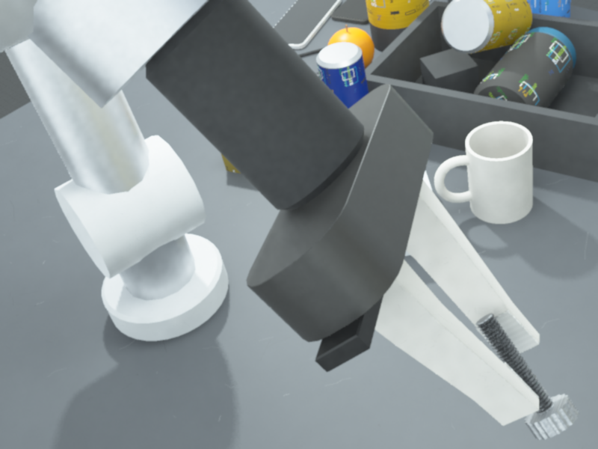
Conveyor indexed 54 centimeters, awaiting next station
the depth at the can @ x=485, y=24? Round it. 92 centimeters
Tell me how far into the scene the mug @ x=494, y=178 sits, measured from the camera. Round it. 82 centimeters
